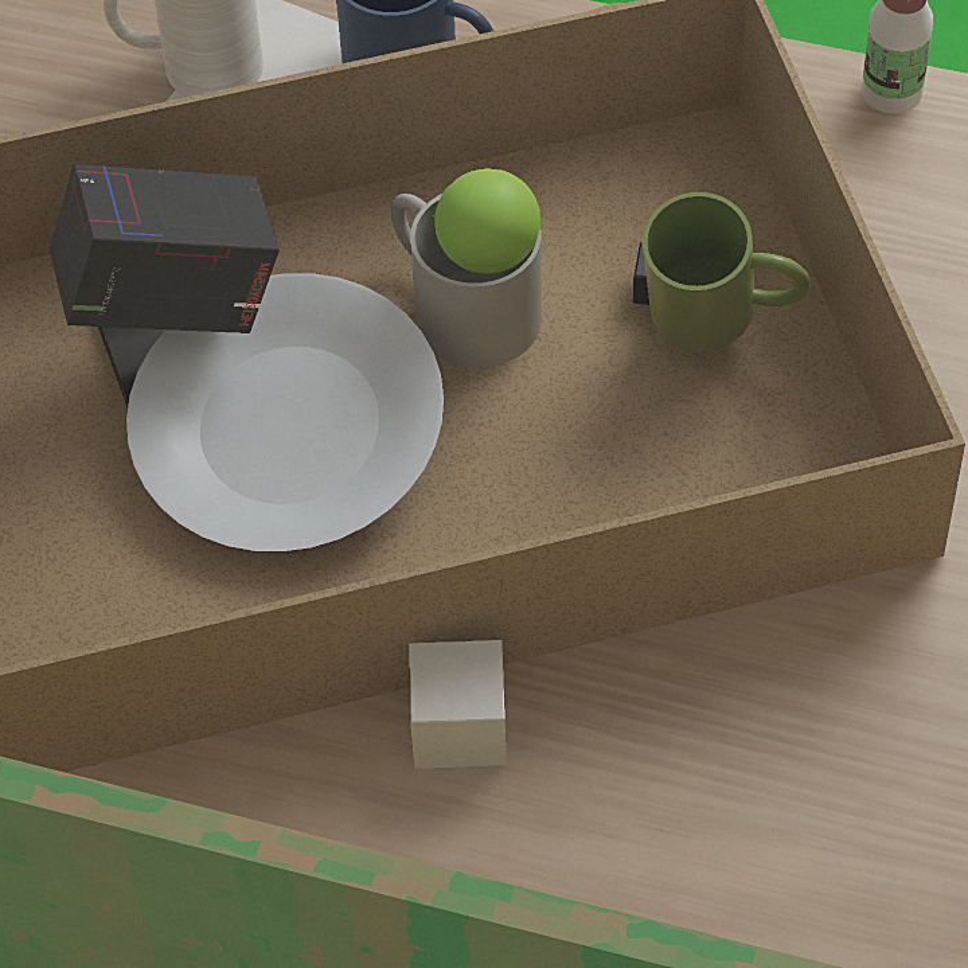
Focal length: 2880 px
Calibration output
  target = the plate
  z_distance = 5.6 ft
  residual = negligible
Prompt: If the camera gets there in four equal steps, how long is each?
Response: 1.4 ft

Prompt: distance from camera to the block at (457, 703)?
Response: approx. 5.1 ft

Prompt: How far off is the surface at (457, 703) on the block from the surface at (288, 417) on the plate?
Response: approx. 0.8 ft

